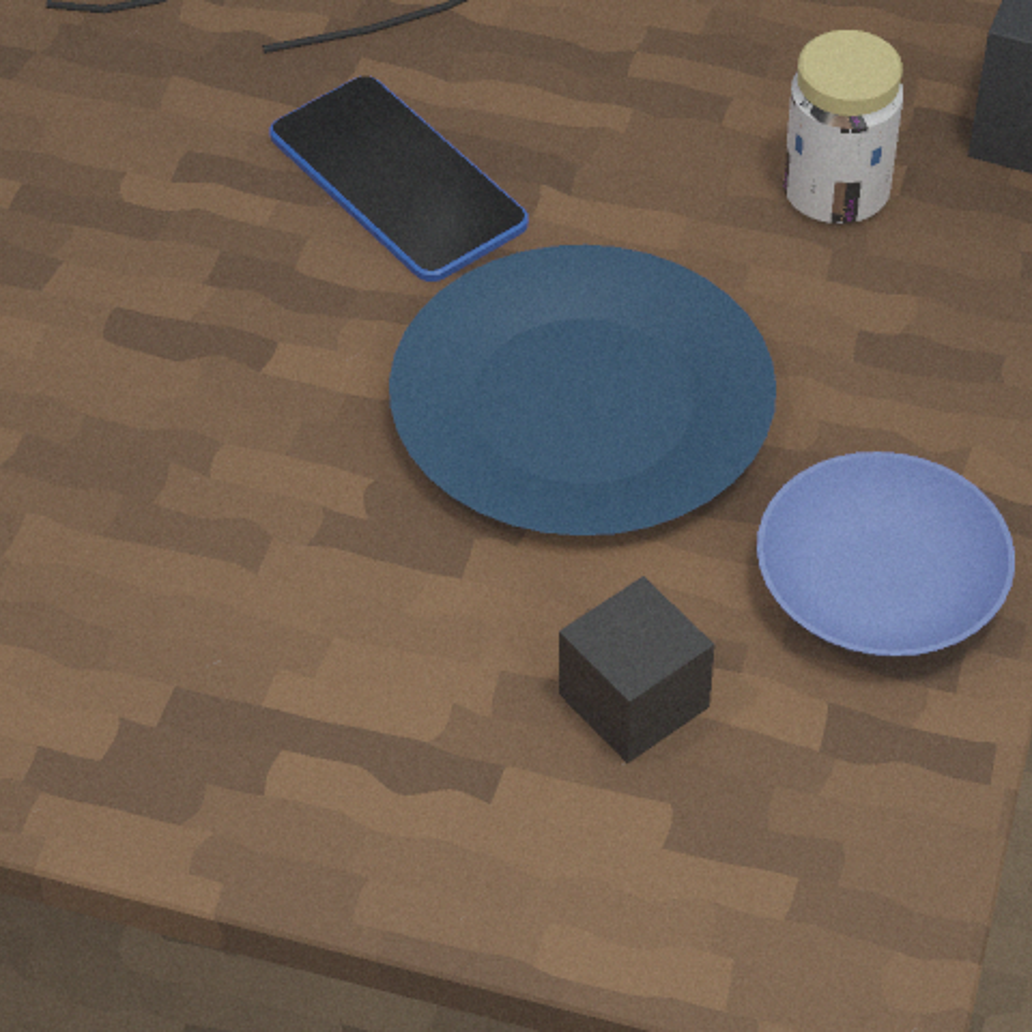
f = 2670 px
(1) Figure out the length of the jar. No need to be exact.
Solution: 11 centimeters.
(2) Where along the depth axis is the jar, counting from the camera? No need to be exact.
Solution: 142 centimeters.
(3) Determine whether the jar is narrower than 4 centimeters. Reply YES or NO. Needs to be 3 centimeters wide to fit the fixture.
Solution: NO.
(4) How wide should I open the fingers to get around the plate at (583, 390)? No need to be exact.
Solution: Somewhere near 20 centimeters.
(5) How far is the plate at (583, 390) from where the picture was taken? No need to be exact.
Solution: I'd say 139 centimeters.
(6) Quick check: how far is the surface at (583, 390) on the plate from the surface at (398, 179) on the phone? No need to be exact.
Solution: I get 18 centimeters.
